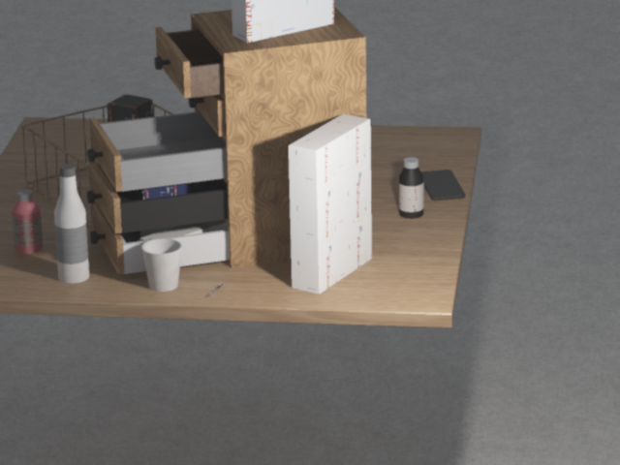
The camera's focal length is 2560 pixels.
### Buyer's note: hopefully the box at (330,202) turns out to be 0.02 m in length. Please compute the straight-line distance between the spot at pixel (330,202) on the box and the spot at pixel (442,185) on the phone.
0.56 m.

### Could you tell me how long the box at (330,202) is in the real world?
0.31 m.

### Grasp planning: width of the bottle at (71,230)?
0.06 m.

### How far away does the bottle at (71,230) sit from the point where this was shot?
4.91 m.

